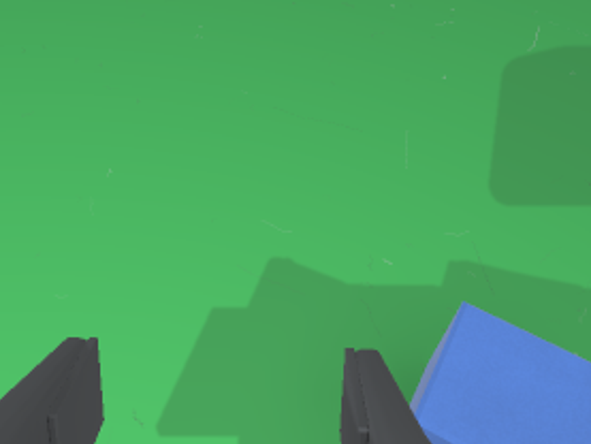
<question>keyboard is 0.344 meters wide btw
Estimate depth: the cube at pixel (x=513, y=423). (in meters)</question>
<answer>about 0.143 meters</answer>
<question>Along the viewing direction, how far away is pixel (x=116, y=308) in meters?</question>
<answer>about 0.19 meters</answer>
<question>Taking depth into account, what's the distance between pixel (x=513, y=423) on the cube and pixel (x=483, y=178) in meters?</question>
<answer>about 0.119 meters</answer>
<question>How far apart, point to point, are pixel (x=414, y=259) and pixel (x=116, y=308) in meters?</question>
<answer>about 0.099 meters</answer>
